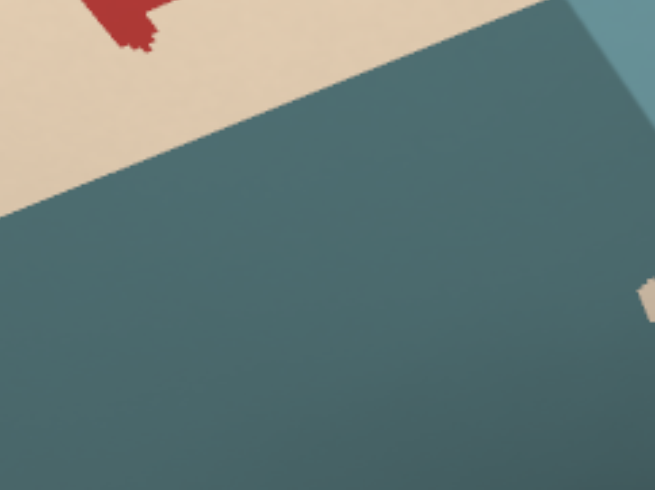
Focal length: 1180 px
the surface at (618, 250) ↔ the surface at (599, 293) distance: 0.5 cm
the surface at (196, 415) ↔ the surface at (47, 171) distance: 2.9 cm
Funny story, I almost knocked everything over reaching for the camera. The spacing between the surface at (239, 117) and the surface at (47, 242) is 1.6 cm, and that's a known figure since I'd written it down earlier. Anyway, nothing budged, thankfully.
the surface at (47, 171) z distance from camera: 7.1 cm
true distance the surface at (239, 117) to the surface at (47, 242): 1.6 cm
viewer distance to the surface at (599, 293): 8.7 cm
